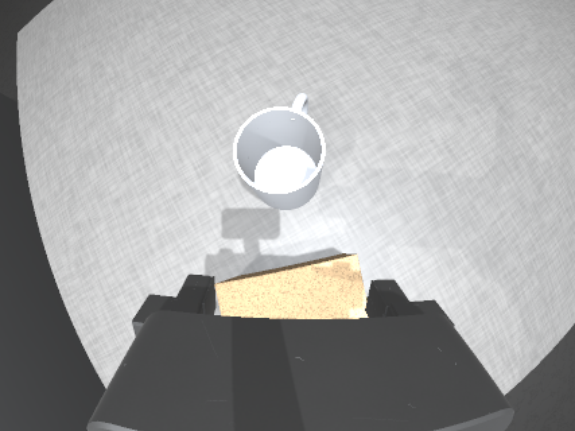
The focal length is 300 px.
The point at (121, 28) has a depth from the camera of 40 centimetres.
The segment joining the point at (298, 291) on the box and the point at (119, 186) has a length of 28 centimetres.
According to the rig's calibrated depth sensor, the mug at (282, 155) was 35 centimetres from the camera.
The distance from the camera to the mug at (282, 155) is 35 centimetres.
